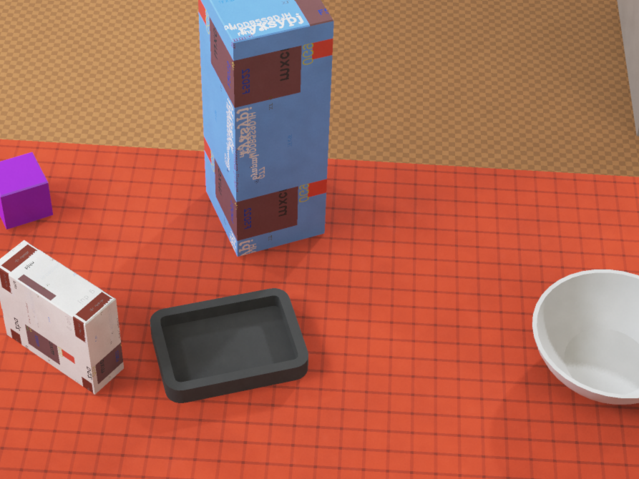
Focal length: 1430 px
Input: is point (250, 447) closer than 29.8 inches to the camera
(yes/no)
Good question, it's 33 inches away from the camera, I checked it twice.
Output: No
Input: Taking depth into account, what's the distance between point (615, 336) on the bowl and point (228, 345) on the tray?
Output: Roughly 9.5 inches
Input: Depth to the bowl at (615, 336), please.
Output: Roughly 35.4 inches
